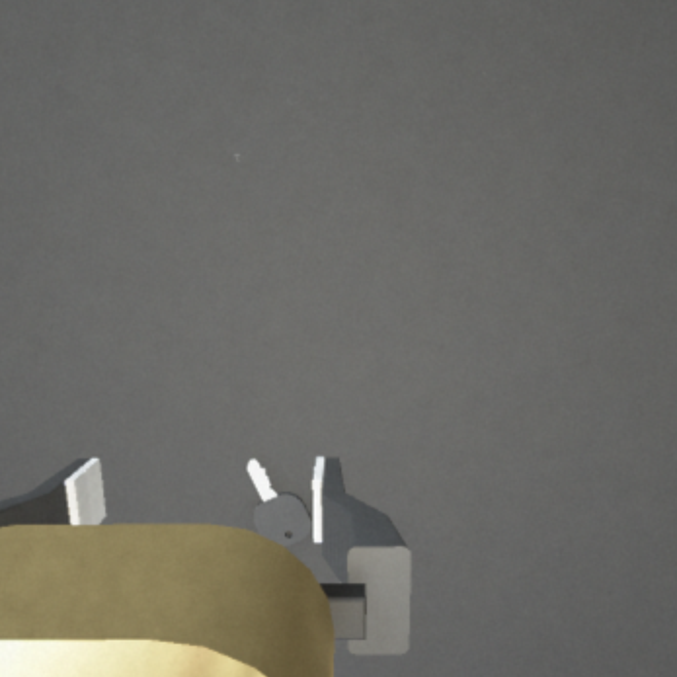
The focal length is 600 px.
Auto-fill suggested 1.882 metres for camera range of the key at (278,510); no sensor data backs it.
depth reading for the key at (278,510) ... 0.285 metres
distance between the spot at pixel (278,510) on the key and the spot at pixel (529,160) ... 0.194 metres
